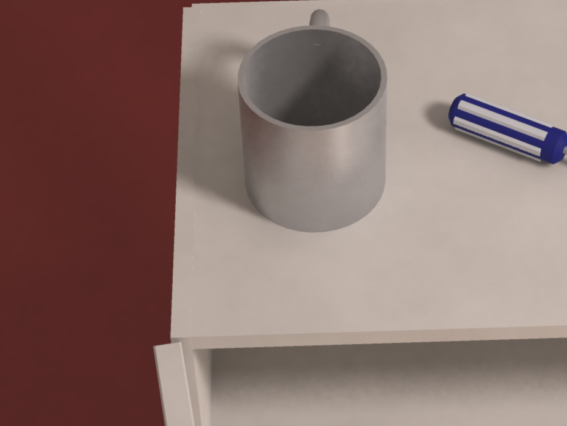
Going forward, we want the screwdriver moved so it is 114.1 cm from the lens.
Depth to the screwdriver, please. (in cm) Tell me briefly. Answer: Close to 91.8 cm.
